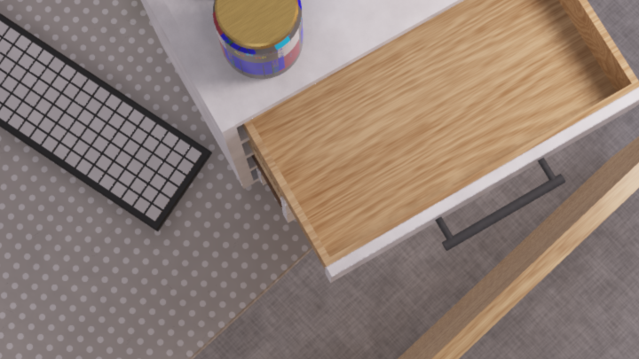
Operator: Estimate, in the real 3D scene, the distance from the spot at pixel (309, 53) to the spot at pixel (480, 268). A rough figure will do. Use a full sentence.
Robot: The distance from the spot at pixel (309, 53) to the spot at pixel (480, 268) is 4 feet.
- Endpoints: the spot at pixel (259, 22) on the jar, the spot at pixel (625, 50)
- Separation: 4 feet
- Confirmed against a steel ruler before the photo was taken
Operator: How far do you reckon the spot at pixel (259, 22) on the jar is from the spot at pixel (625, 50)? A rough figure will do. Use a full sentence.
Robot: Measured point to point, the spot at pixel (259, 22) on the jar and the spot at pixel (625, 50) are 4 feet apart.
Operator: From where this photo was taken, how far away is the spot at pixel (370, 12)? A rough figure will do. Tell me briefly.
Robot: The depth of the spot at pixel (370, 12) is 4 feet.
